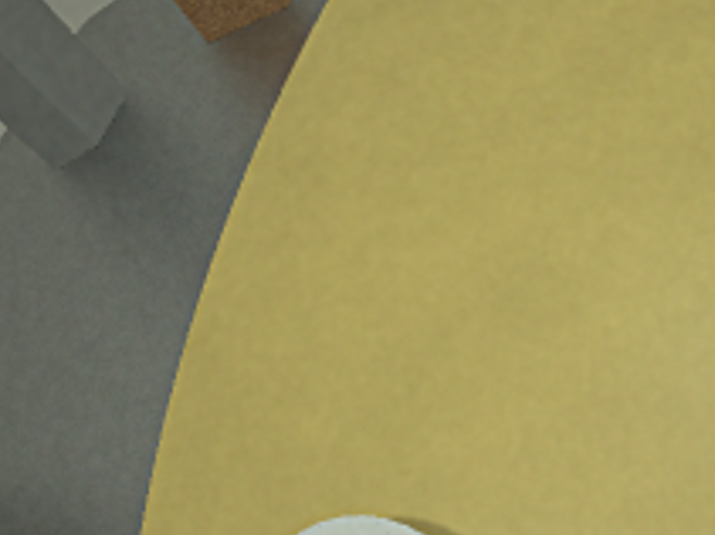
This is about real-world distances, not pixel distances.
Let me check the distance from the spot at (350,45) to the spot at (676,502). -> Approximately 43 cm.
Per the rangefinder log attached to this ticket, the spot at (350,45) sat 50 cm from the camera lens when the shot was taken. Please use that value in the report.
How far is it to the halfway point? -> That comes to 25 cm.
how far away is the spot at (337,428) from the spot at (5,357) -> I get 240.9 cm.
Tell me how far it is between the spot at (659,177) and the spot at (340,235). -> 17.6 cm
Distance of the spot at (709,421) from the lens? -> 19.6 cm.
